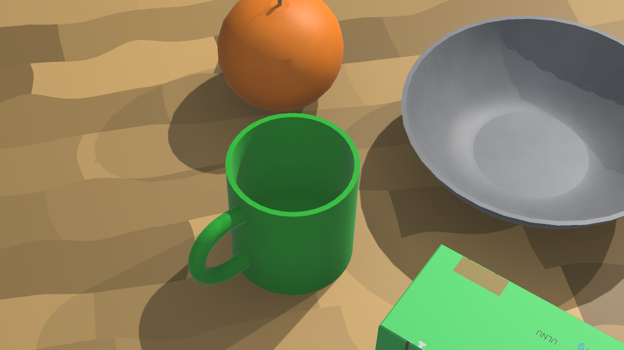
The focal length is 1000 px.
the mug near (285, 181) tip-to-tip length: 102 millimeters.
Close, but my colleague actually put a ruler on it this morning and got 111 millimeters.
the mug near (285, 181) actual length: 111 millimeters.
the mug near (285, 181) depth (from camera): 661 millimeters.
